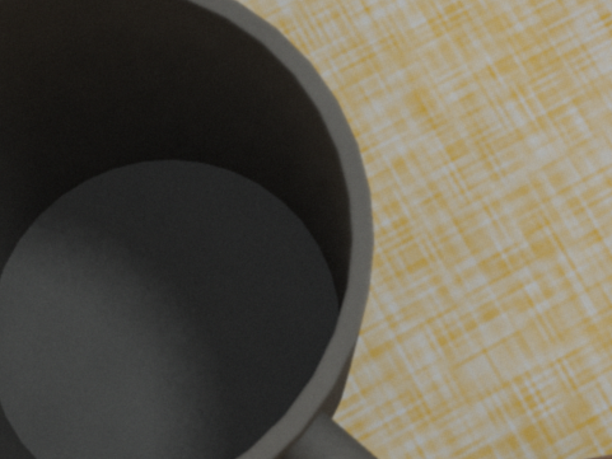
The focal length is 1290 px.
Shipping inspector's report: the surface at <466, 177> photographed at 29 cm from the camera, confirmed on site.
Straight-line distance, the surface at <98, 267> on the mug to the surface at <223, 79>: 8 cm.
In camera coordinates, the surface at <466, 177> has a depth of 29 cm.
